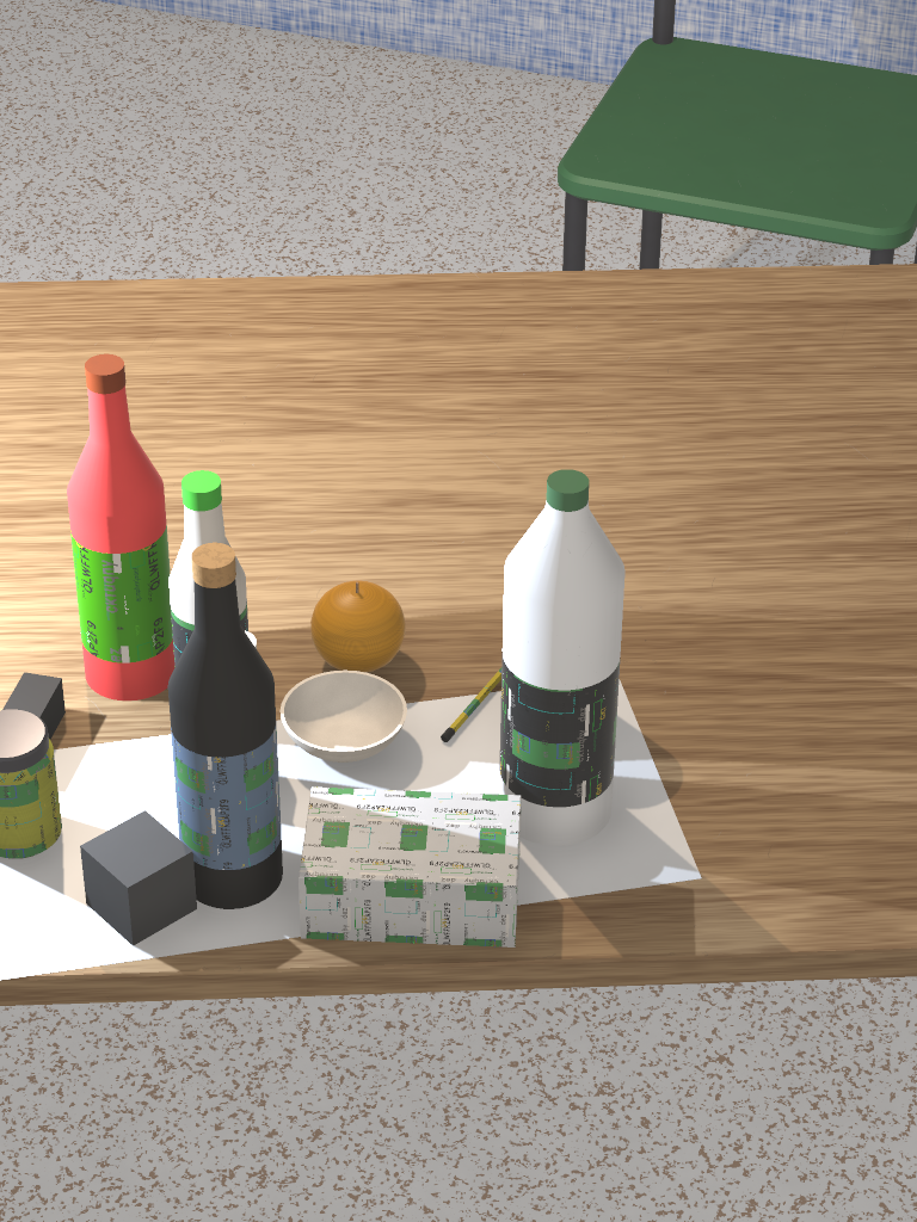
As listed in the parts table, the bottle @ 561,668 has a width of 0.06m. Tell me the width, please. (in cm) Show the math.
Actual size = 6.0 cm (as stated)
Answer: 6.0 cm
